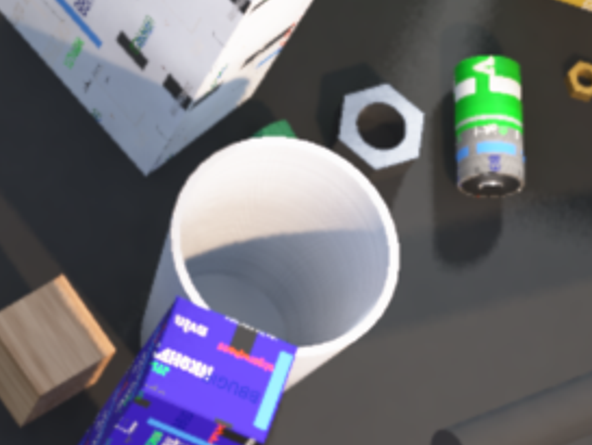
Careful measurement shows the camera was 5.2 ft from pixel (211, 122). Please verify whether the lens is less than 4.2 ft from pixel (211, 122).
No

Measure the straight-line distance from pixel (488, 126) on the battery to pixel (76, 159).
Roughly 0.4 ft

